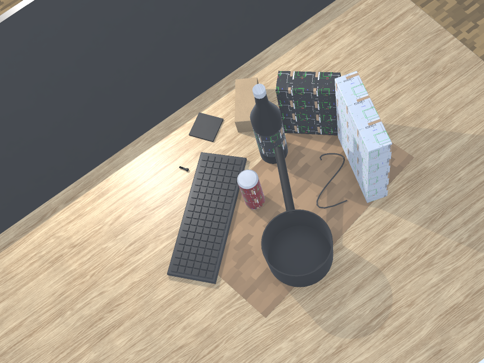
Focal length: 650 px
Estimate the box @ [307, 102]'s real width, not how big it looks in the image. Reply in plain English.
I'd put it at 0.14 m.

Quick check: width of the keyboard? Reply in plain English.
That'd be about 0.13 m.

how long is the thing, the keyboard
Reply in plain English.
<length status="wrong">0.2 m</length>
Approximately 0.36 m.

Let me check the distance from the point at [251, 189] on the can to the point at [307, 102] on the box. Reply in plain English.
approx 0.26 m

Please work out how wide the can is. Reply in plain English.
I'd put it at 0.05 m.

